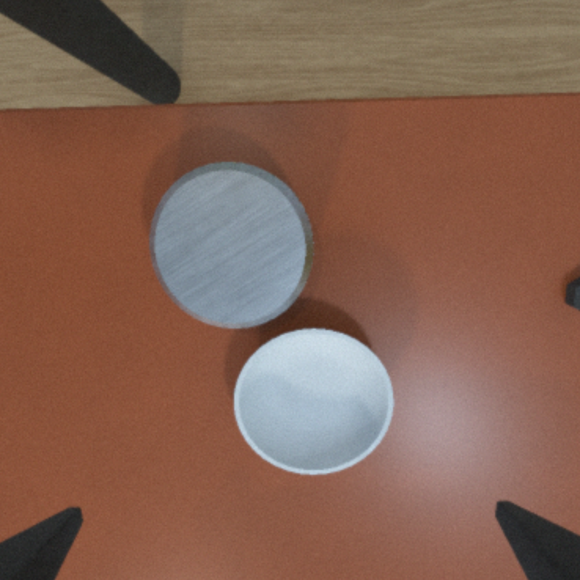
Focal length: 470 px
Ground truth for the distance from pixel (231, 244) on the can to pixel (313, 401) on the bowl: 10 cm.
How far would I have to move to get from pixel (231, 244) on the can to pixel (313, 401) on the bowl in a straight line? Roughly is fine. I'll go with the given 10 cm.
